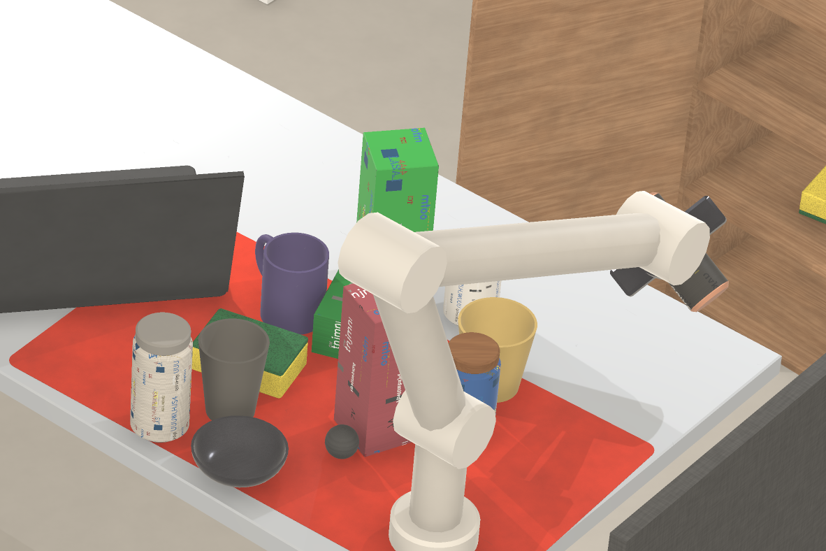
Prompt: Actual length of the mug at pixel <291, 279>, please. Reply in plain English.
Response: That's around 0.11 m.

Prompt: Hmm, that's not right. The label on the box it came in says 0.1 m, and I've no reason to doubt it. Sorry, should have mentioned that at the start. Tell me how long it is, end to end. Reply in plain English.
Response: 0.1 m end to end.

